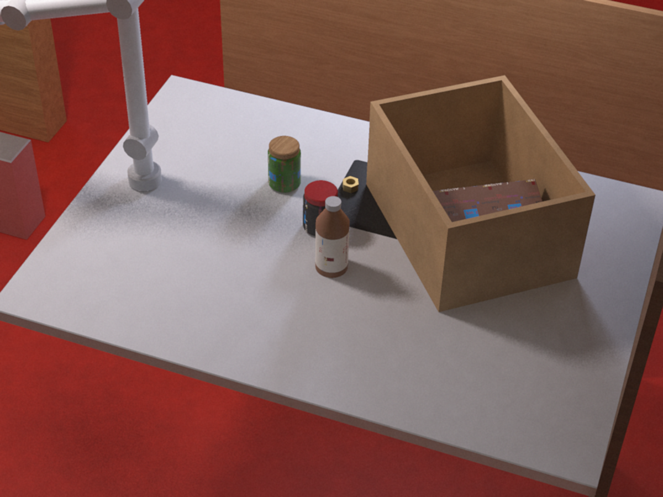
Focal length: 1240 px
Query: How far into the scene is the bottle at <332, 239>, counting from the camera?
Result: 8 feet.
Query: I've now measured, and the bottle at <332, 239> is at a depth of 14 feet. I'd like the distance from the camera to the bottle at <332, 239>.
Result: 14 feet.
